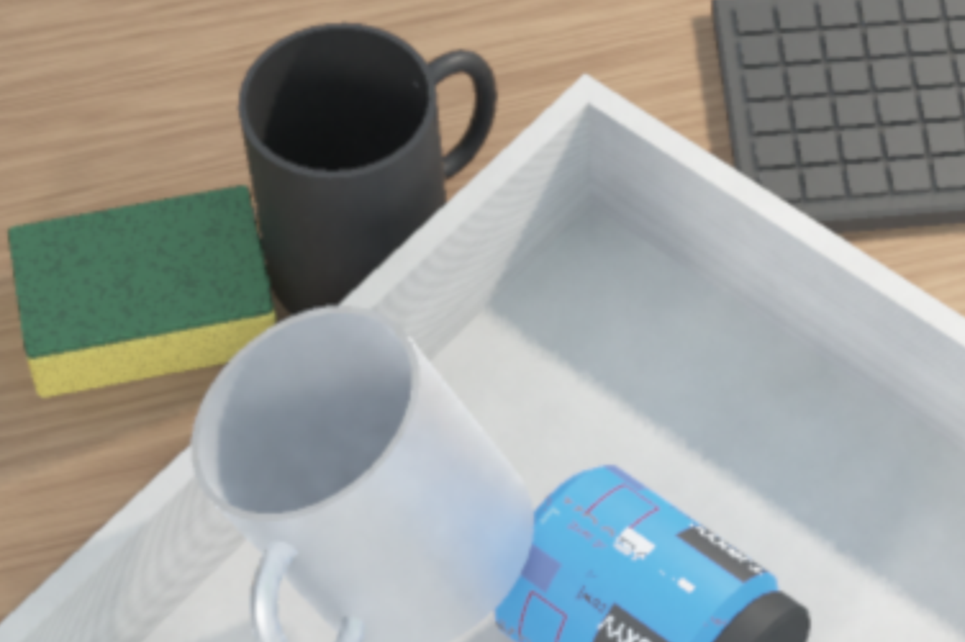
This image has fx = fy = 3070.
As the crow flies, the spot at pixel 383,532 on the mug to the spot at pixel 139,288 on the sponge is 23.4 centimeters.
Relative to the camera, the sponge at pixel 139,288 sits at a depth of 126.9 centimeters.
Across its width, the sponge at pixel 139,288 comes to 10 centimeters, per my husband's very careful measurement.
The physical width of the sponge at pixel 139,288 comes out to 10 centimeters.
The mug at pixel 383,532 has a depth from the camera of 108.9 centimeters.
